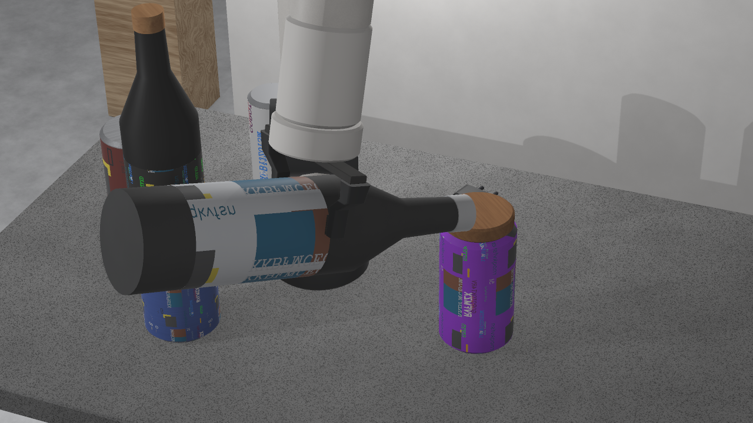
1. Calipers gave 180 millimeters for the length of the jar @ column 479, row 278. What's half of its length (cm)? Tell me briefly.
Going by the figure you gave, it's 9 centimetres.
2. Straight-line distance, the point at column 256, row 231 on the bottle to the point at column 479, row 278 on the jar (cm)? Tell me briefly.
I get 42.7 centimetres.
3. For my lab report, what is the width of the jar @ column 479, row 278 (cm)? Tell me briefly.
8.2 centimetres
